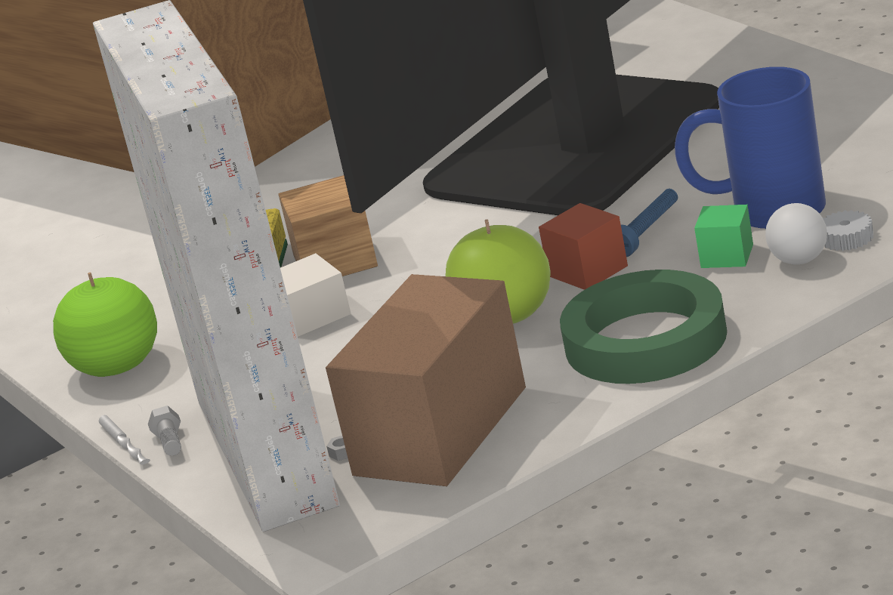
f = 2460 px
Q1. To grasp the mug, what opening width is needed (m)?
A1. 0.1

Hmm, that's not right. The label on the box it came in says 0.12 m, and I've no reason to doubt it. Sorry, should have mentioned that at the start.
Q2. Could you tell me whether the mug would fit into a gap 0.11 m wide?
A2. nope

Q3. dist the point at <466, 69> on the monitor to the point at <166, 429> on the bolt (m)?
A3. 0.42

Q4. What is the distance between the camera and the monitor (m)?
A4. 2.12

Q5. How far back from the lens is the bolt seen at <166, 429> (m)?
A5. 1.92

